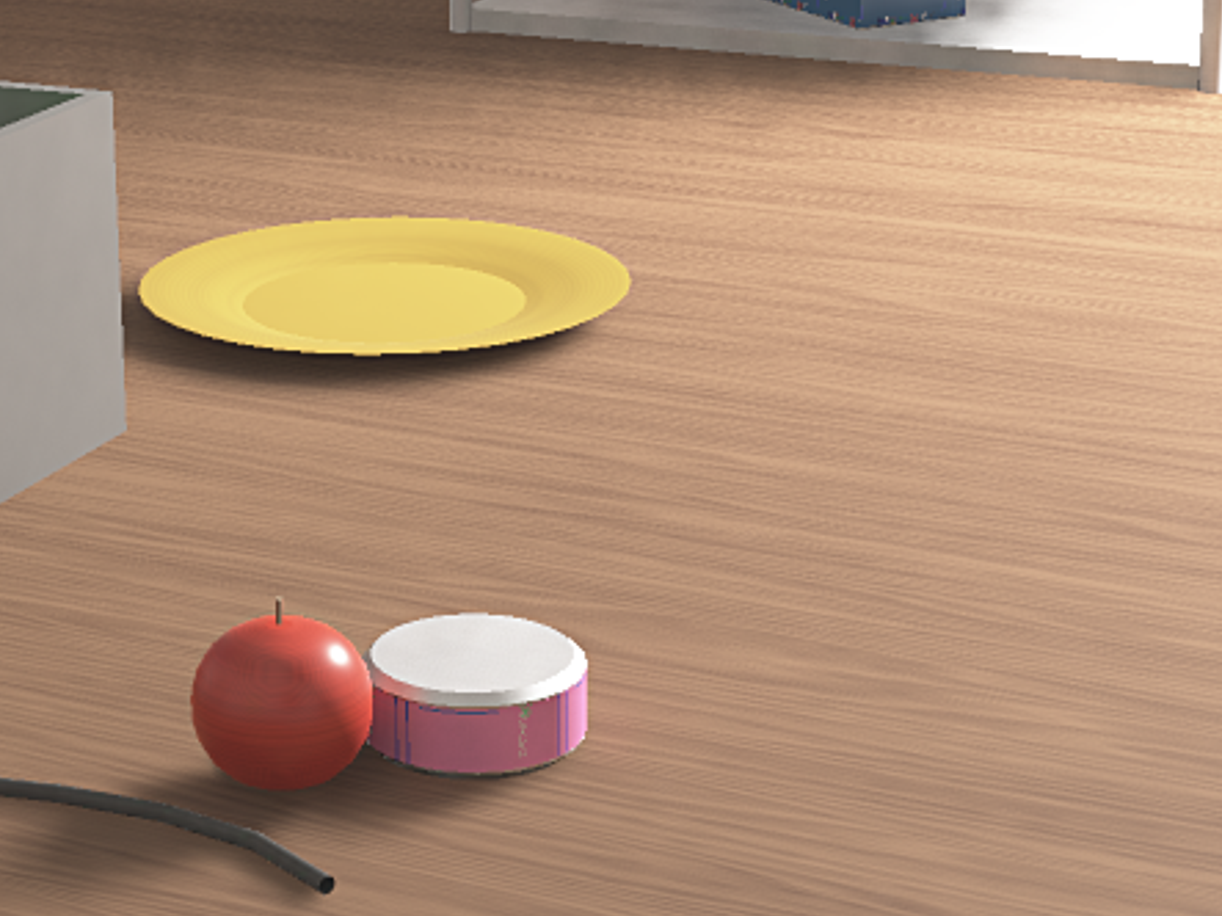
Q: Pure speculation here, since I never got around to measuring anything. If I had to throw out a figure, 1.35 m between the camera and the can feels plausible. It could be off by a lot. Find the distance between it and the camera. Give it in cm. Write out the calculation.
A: Physical span ≈ 7.8 cm
Edge pixels: (373, 698), (583, 698)
Span in the image = 583 - 373 = 210 px
Focal length ≈ 3310 px
Depth = focal length · physical span / span in the image = 3310 · 7.8 / 210 = 122.9 cm
